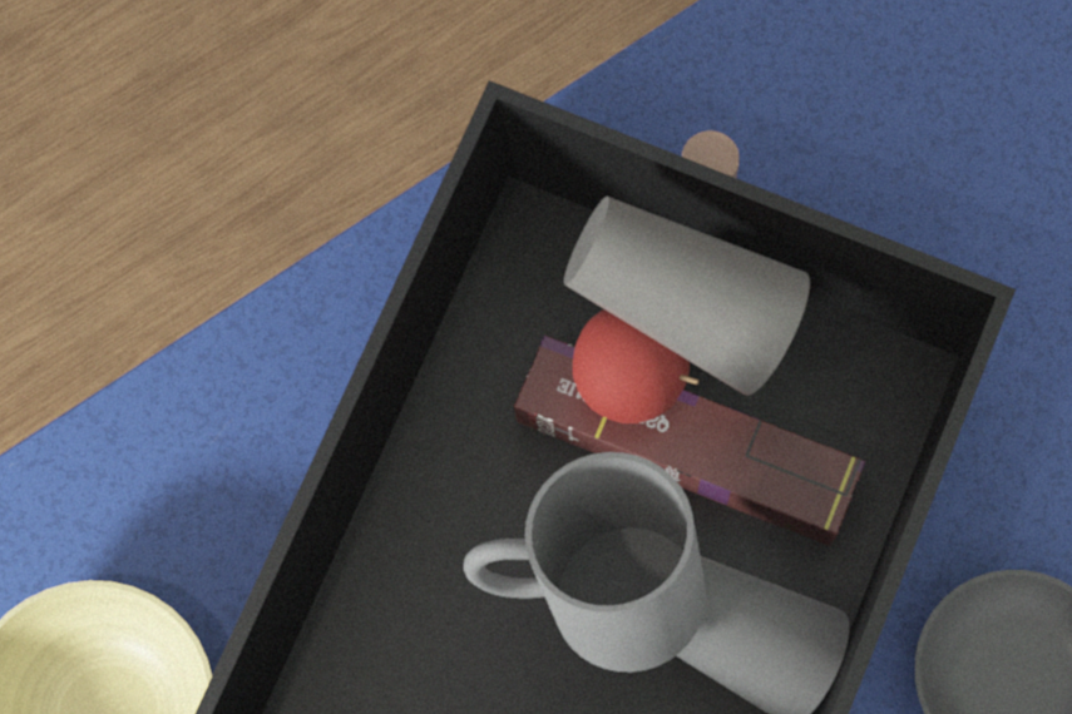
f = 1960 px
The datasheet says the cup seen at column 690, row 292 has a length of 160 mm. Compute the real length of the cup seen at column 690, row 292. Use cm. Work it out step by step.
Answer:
True size ≈ 16.0 cm, as given
There's nothing to calculate: the length is 16.0 cm.
